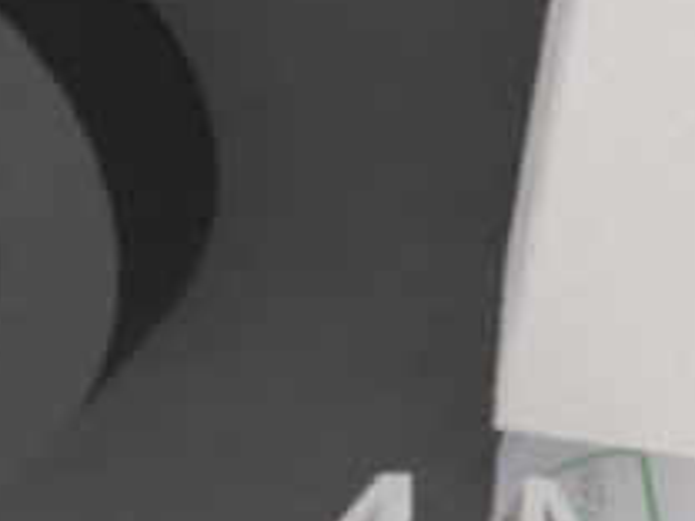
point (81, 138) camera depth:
15.1 centimeters
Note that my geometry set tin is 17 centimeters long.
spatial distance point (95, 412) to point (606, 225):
15.4 centimeters
